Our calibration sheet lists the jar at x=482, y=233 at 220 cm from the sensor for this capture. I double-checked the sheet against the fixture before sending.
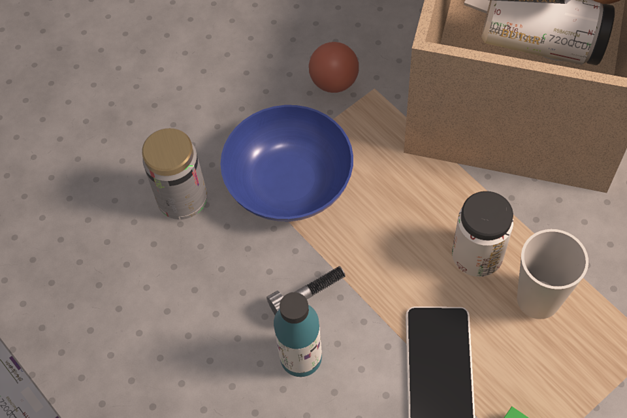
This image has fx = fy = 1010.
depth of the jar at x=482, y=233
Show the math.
Depth = 220.0 cm (given)
There's nothing to calculate: the depth is 220.0 cm.
